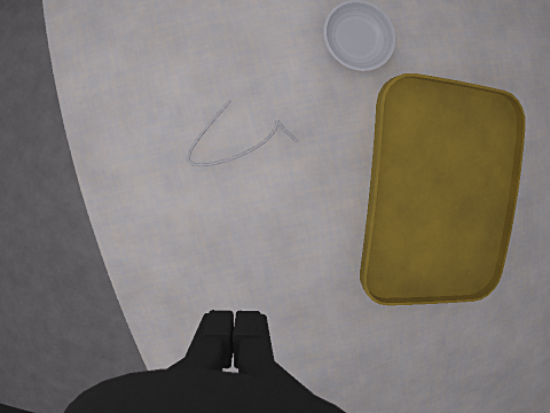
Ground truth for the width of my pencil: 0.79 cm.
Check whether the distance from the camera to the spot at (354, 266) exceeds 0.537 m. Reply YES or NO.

NO

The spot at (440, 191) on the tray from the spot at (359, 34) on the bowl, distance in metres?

Just about 0.212 m.

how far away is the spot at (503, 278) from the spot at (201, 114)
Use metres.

It's about 0.473 m.

